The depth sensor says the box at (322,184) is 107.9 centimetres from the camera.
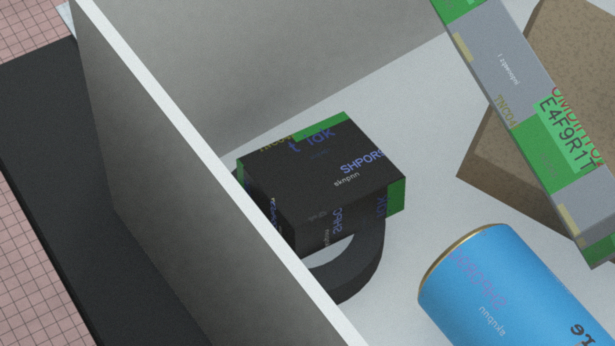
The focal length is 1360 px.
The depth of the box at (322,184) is 107.9 centimetres.
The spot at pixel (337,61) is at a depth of 119.8 centimetres.
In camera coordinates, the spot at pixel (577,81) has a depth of 111.9 centimetres.
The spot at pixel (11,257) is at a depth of 255.6 centimetres.
